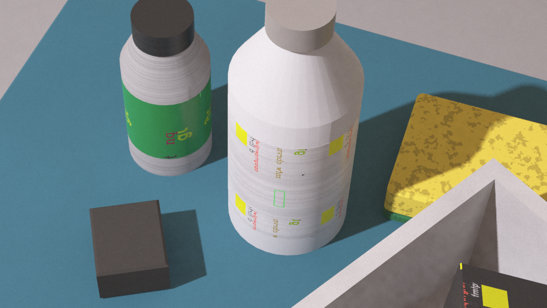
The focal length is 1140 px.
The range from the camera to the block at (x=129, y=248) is 54.7 cm.
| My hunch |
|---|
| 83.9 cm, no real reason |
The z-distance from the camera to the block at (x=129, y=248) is 54.7 cm.
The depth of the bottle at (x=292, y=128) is 49.4 cm.
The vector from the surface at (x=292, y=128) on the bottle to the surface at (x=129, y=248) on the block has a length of 10.9 cm.
